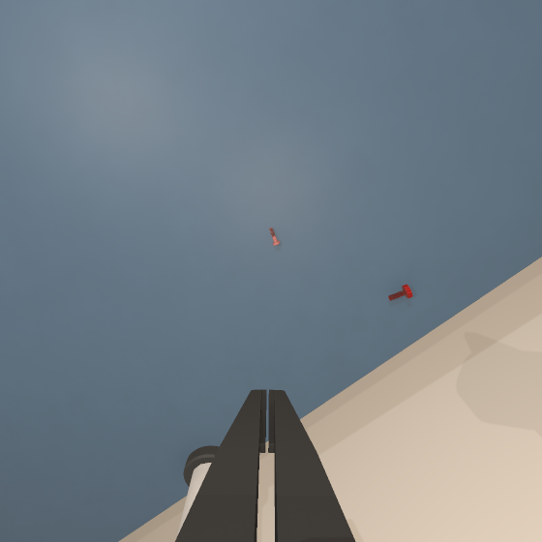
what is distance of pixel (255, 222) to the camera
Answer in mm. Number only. 436
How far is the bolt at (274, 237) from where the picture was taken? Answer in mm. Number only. 435
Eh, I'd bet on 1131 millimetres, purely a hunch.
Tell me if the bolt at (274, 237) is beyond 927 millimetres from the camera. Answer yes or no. No
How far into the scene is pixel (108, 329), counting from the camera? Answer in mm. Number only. 484
